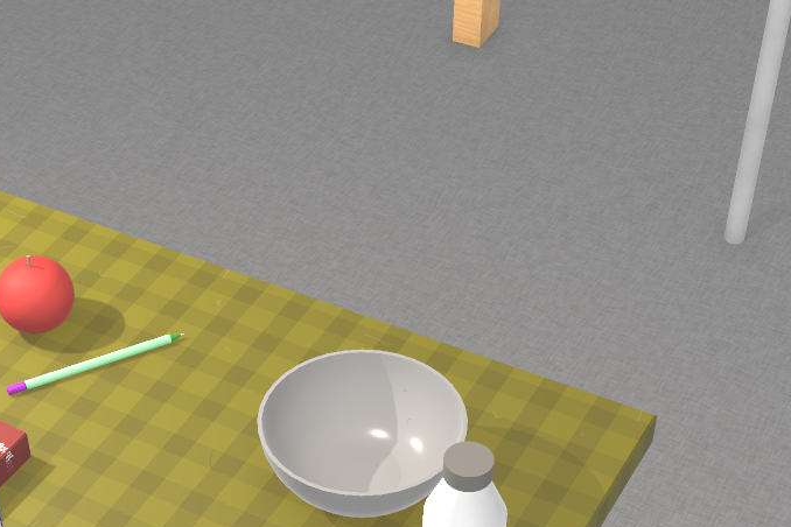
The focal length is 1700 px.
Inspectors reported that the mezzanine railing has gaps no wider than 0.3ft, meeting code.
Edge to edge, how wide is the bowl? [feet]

0.5

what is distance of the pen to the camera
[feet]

4.3

